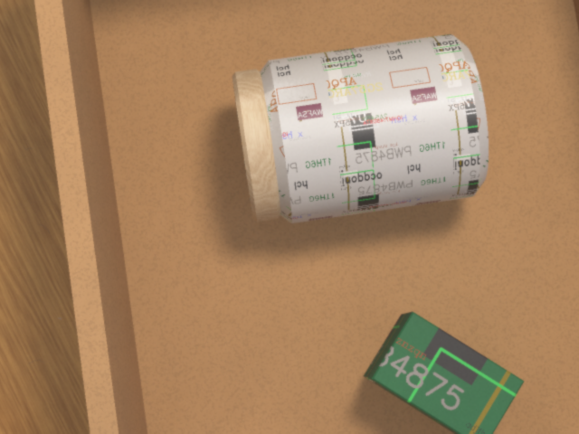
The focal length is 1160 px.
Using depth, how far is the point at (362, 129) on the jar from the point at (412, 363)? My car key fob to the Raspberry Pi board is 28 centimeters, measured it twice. It's about 12.2 centimeters.
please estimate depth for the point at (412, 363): It's about 59.3 centimeters away.
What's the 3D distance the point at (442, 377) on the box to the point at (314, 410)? 8.6 centimeters
